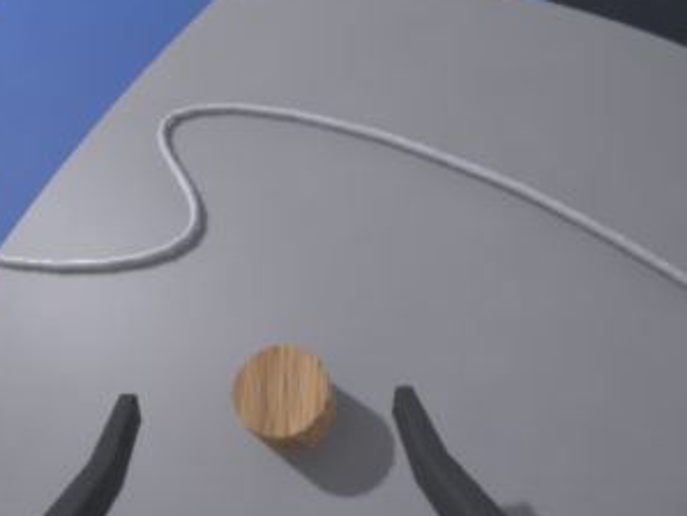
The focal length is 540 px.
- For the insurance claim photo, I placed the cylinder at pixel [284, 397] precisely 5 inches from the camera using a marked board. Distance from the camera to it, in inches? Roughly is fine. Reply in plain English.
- That's given as 5 inches.
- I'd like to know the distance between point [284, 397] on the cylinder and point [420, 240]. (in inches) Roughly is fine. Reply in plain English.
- Straight line: 3 inches.
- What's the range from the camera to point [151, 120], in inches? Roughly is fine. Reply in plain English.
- Depth: 8 inches.
